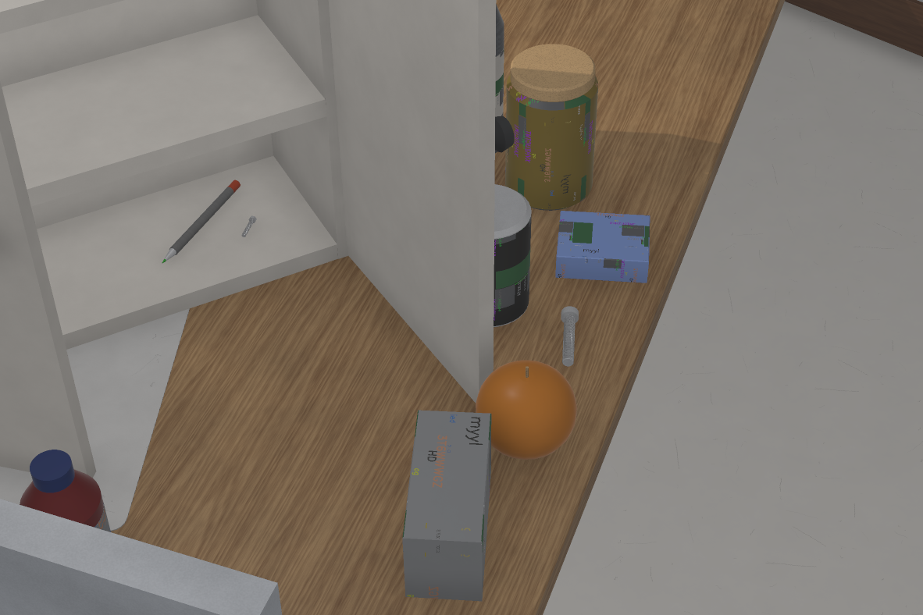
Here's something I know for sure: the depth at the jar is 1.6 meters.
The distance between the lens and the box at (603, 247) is 1.59 meters.
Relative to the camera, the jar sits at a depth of 1.6 meters.
